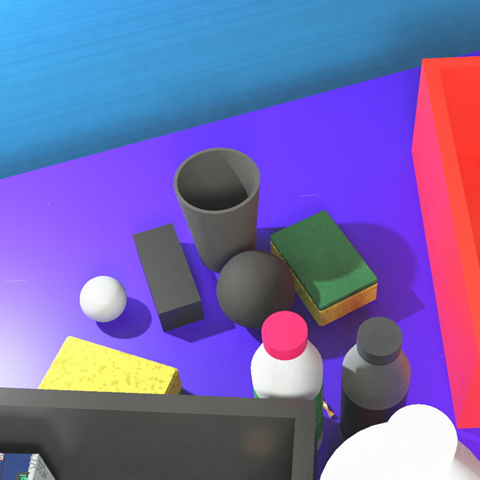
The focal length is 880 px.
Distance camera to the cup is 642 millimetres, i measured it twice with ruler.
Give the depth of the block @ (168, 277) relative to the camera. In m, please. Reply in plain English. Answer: 0.621 m from the camera.
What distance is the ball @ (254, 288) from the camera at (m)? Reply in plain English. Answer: It's 0.582 m away.
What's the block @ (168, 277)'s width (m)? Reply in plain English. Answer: 0.031 m
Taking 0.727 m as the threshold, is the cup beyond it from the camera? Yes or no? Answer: No.
